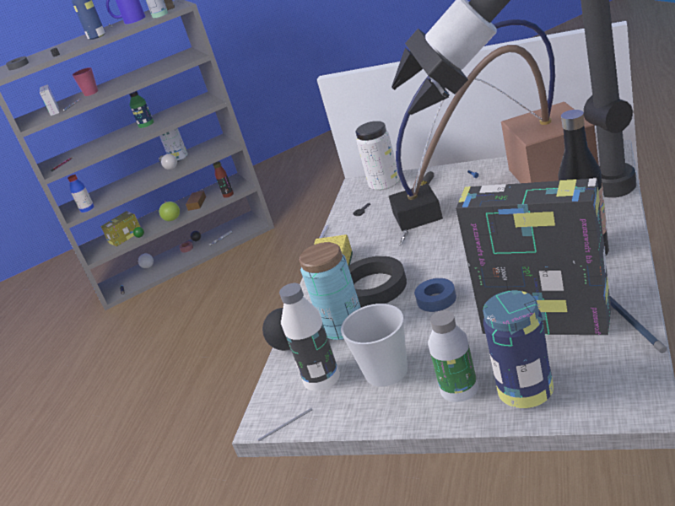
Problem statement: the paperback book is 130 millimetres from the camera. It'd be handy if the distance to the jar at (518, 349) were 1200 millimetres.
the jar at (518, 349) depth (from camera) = 939 millimetres
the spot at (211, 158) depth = 2908 millimetres
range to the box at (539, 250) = 1026 millimetres
